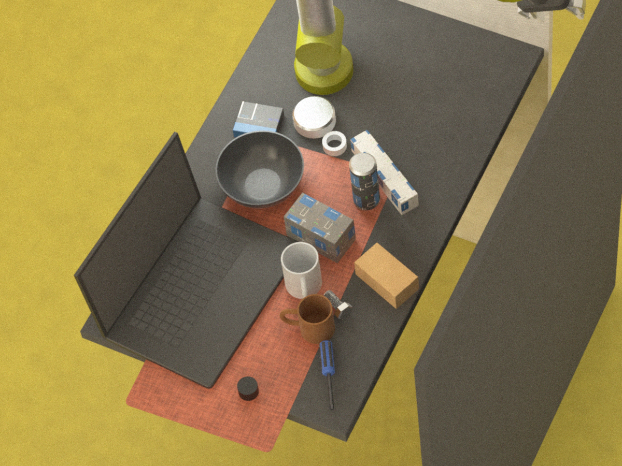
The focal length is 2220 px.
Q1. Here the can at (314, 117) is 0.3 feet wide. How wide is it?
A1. Based on your figure, 0.3 feet.

